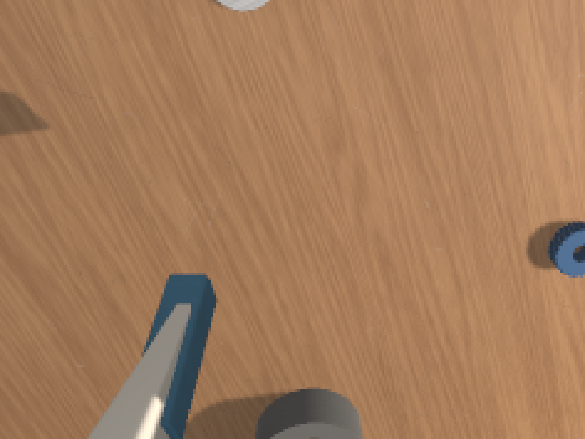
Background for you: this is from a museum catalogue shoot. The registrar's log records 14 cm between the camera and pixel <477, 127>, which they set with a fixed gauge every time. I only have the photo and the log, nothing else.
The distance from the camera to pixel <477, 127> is 14 cm.
